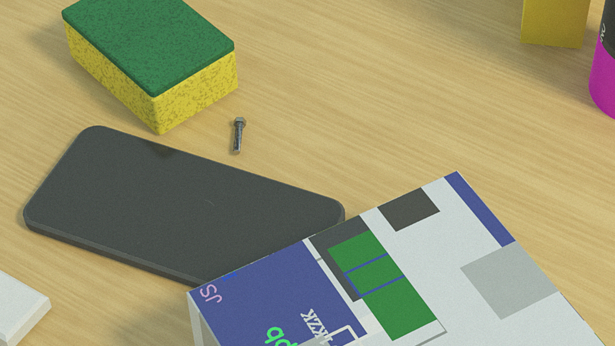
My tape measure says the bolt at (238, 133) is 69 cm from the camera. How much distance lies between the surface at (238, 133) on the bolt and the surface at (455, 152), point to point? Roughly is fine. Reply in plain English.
I get 12 cm.
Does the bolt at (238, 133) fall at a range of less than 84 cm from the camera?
Yes
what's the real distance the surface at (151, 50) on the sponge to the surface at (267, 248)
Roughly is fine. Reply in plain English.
14 cm
